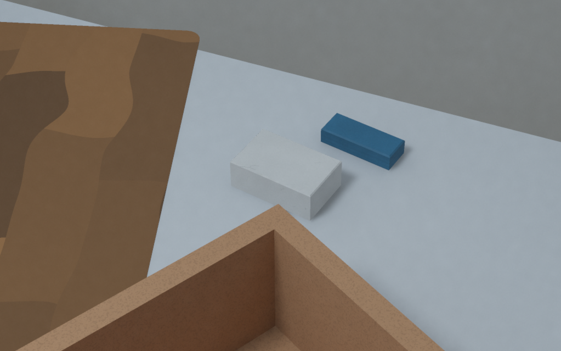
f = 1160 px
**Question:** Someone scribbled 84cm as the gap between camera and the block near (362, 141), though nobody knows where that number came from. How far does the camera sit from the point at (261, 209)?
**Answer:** About 67.1cm.

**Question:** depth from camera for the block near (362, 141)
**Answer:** About 69.6cm.

